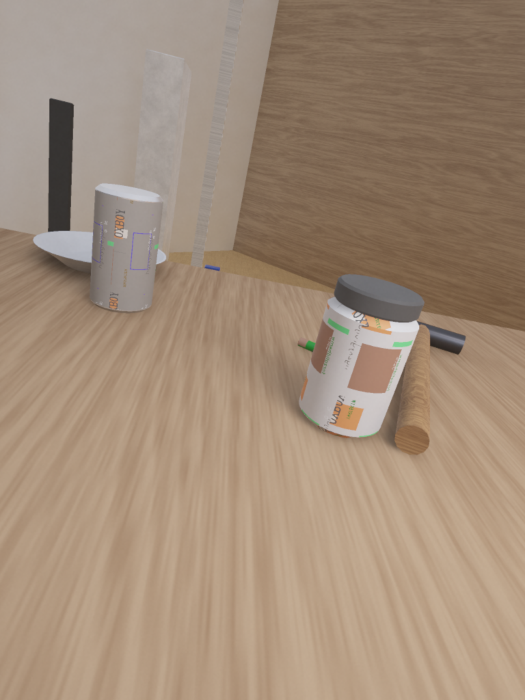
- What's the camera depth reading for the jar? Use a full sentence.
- In camera coordinates, the jar has a depth of 0.293 m.
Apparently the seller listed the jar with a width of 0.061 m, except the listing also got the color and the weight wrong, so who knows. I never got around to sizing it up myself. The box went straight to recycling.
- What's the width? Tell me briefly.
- The width across the jar works out to 0.065 m.
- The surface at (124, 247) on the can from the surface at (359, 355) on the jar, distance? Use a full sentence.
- Going straight from the surface at (124, 247) on the can to the surface at (359, 355) on the jar covers 0.262 m.
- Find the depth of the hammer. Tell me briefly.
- The camera depth at the hammer is 0.379 m.
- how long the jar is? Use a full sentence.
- The span of the jar along its longest direction is 0.121 m.
